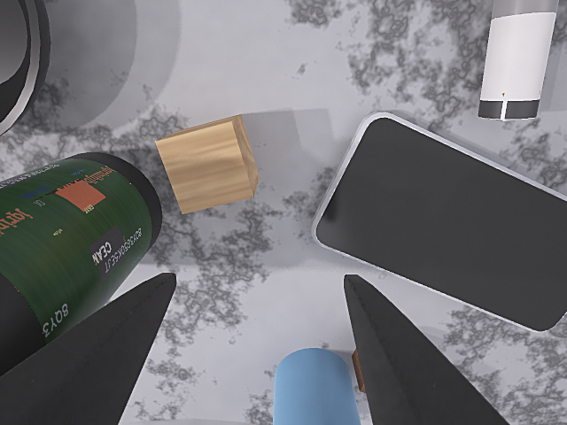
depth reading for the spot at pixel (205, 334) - 0.203 m.
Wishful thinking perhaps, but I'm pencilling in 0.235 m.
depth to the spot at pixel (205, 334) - 0.203 m.
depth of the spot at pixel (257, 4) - 0.147 m.
